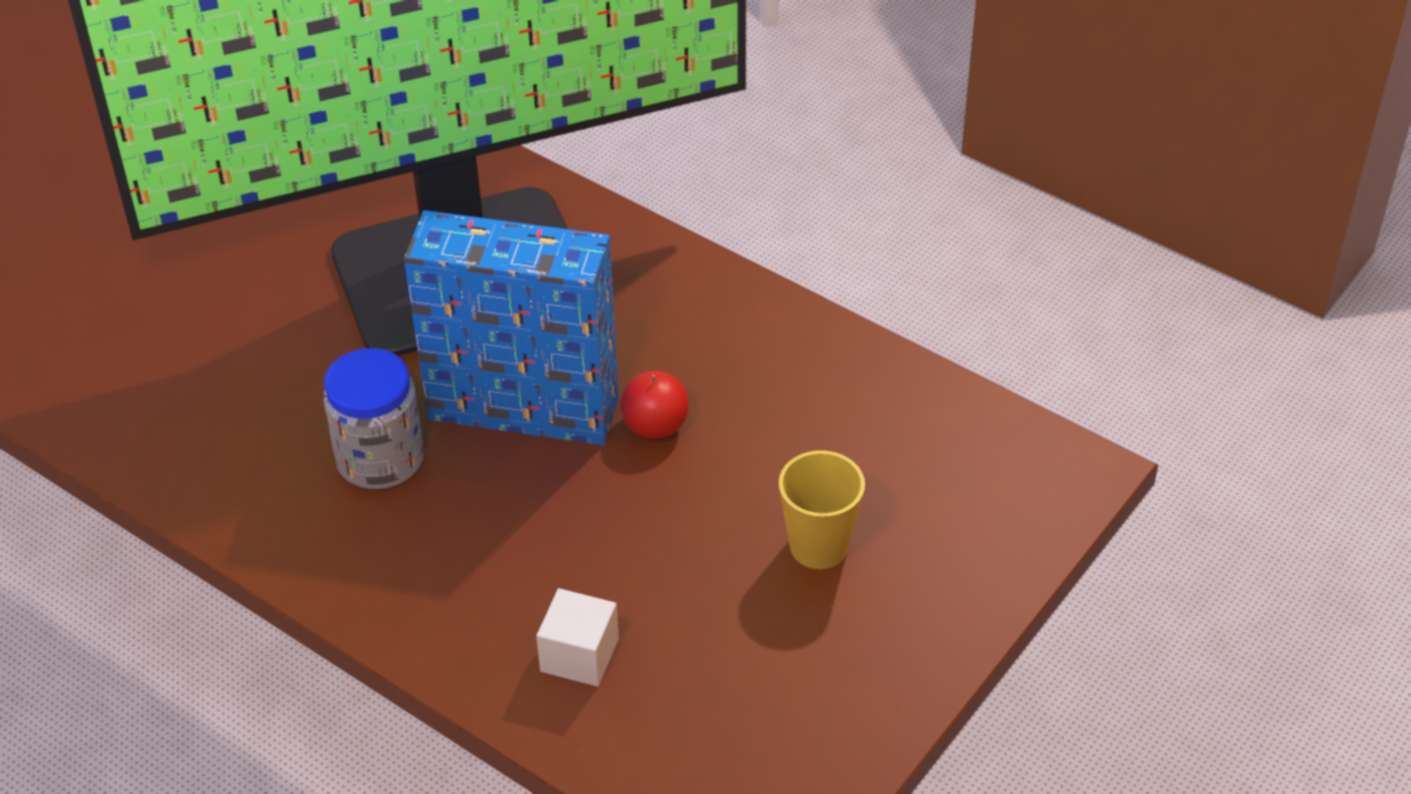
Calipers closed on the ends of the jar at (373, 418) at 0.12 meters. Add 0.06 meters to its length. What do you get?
0.18 meters

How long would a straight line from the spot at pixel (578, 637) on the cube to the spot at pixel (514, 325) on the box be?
0.28 meters

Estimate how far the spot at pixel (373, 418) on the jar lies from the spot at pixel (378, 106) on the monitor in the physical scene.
0.27 meters

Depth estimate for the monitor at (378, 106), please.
1.97 meters

